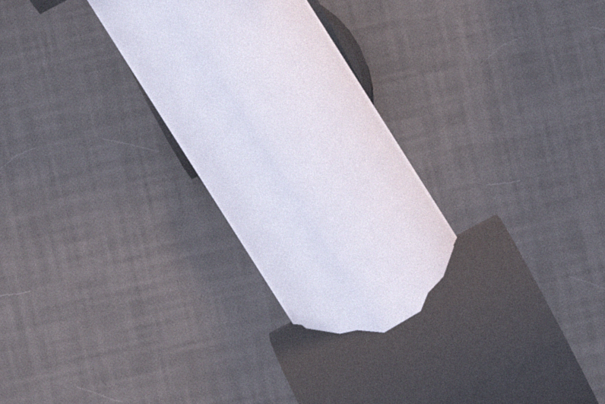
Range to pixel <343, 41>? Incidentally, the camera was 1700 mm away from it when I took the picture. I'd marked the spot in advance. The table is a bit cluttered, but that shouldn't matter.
1700 mm
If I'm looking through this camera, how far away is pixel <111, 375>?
1729 mm
